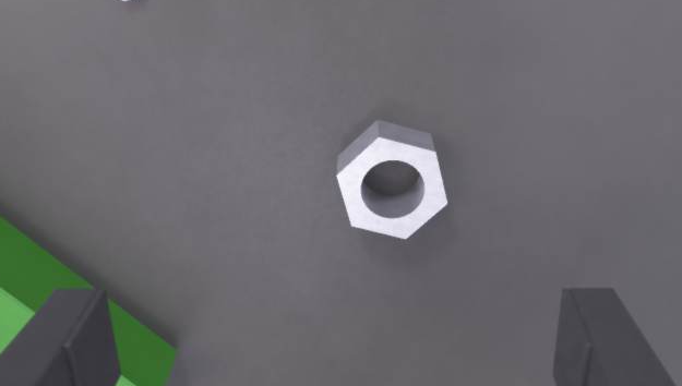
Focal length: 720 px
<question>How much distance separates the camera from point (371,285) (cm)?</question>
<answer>About 26.4 centimetres</answer>
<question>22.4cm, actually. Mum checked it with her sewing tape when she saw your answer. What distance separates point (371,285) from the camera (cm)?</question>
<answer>22.4 centimetres</answer>
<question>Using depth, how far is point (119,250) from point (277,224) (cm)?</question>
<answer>About 4.9 centimetres</answer>
